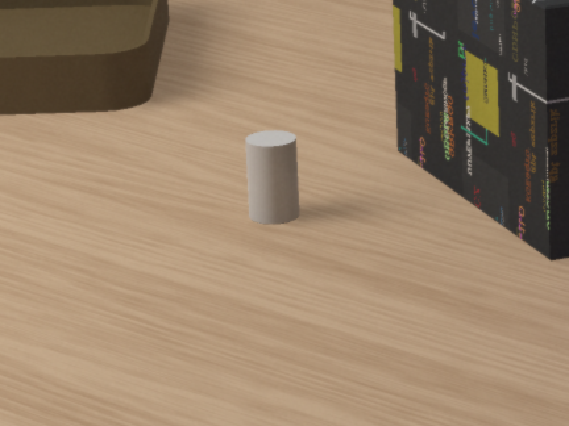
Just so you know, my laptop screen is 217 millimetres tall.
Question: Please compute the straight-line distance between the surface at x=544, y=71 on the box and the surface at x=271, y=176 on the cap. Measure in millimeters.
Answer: approx. 110 millimetres

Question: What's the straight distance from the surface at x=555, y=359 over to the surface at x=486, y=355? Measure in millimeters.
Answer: approx. 21 millimetres

